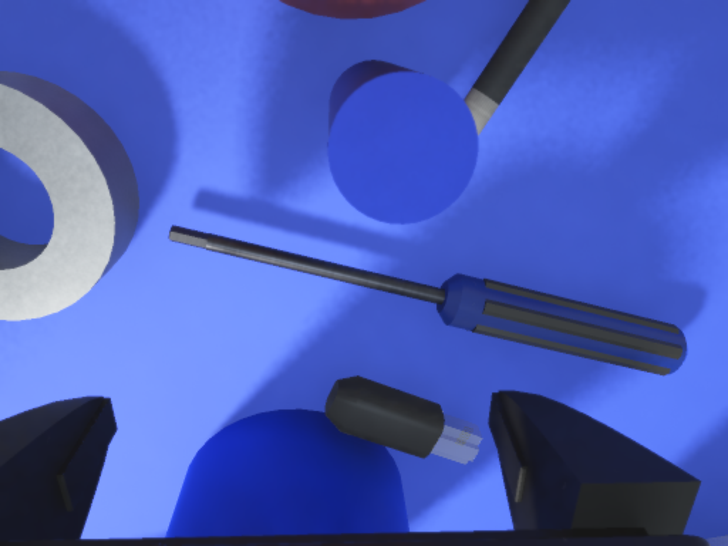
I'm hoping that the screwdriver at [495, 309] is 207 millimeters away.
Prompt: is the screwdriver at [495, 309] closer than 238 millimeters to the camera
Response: yes

